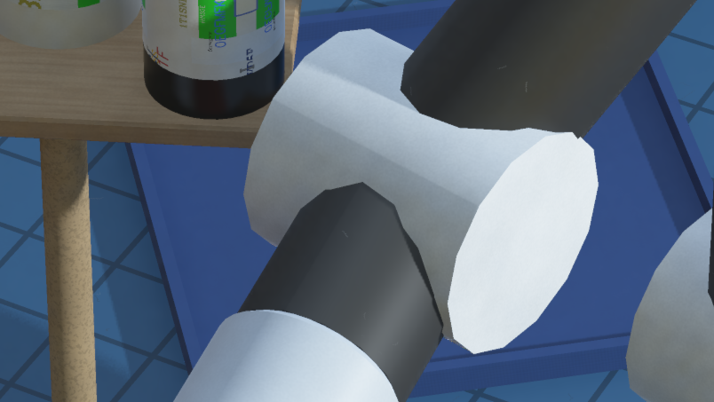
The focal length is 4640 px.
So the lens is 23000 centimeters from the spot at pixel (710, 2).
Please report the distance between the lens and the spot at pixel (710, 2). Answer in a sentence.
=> It looks closer to 183 centimeters, so I'd double-check that 23000 centimeters.
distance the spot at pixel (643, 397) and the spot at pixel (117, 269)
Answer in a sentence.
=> The distance is about 29 centimeters.
